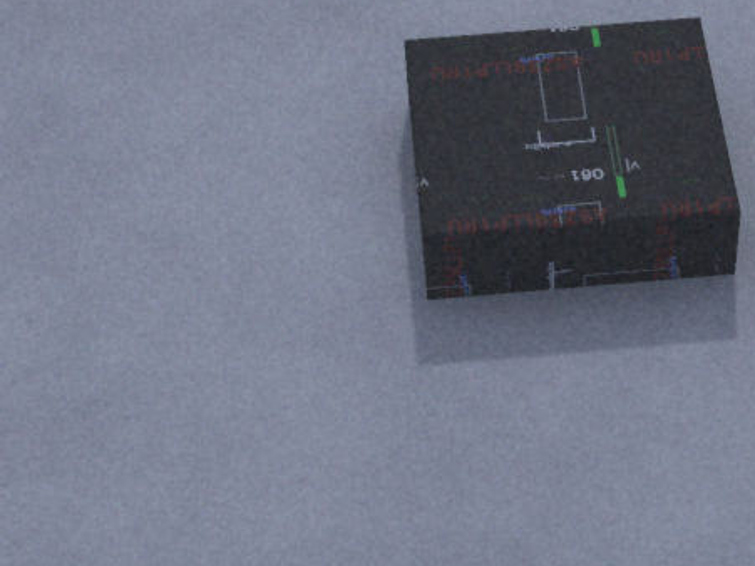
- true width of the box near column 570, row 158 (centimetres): 8.5
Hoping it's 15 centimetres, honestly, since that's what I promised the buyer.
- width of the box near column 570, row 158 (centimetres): 8.5
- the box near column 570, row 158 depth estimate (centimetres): 62.6
